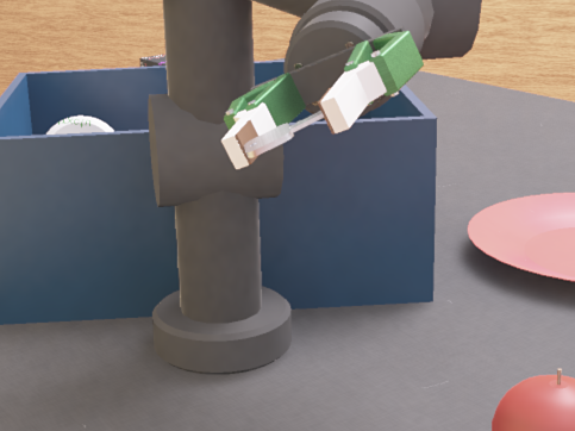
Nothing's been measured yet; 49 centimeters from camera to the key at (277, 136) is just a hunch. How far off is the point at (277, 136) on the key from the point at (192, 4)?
26.8 centimeters
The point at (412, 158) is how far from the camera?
92 centimeters
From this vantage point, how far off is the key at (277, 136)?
52.8 centimeters
